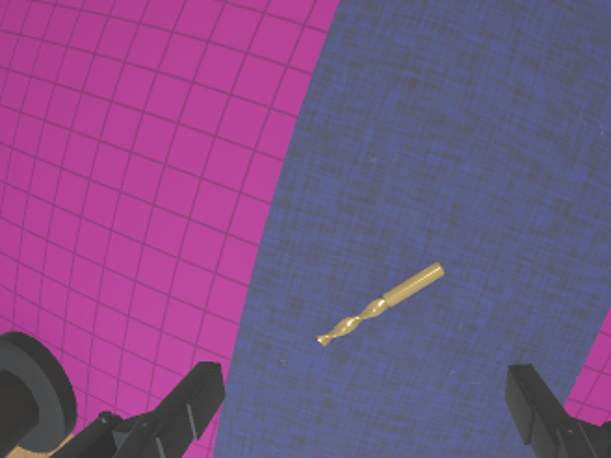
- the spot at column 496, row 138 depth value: 8.8 in
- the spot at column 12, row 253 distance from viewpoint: 11 in
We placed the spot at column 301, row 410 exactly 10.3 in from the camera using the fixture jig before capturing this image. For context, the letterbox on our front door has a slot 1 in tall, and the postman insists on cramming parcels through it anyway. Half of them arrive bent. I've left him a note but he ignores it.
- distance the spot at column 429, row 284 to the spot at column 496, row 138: 3.3 in
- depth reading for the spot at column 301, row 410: 10.3 in
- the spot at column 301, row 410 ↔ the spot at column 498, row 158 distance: 7.1 in
